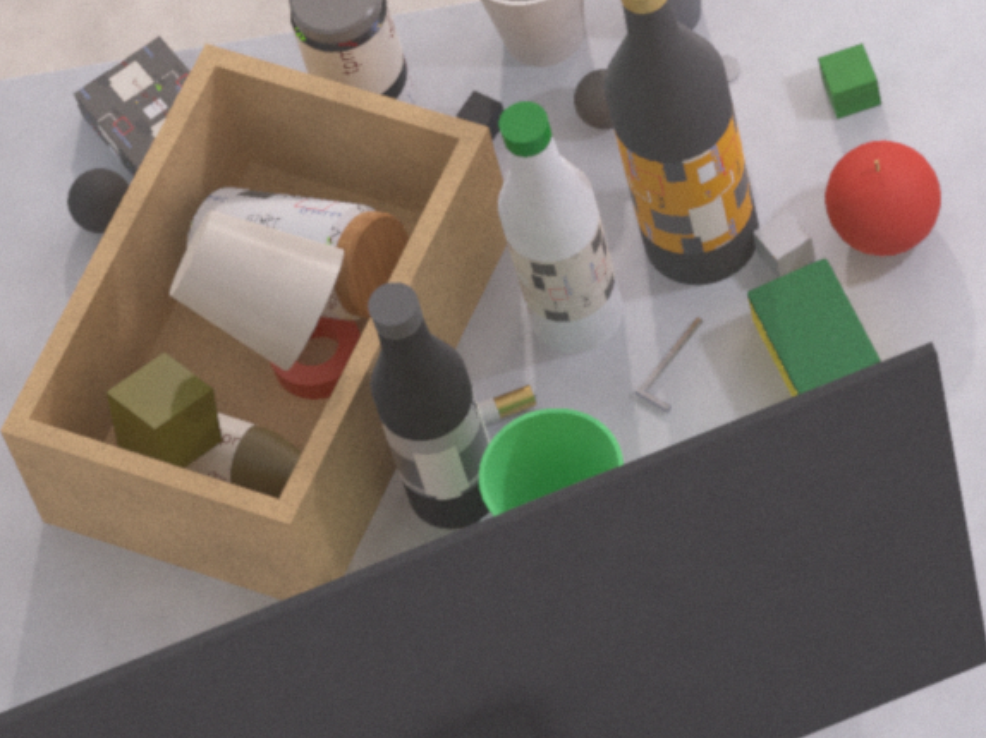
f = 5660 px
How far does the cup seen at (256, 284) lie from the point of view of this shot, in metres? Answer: Estimated at 3.47 meters.
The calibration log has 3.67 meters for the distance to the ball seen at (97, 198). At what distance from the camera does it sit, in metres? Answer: The depth is 3.67 meters.
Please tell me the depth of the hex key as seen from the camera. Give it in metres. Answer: The depth is 3.6 meters.
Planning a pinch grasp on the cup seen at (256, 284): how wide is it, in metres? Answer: 0.09 meters
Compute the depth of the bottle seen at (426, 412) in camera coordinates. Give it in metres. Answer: Depth: 3.44 meters.
